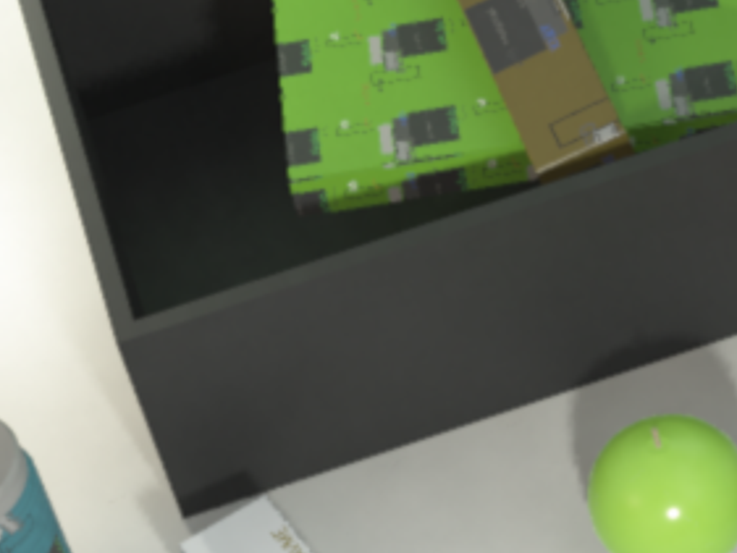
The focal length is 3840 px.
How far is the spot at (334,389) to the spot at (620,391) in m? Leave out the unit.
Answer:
0.14
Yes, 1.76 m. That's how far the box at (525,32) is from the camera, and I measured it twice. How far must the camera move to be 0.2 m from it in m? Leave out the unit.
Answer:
1.56
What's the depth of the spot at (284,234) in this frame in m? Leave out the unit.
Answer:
1.89
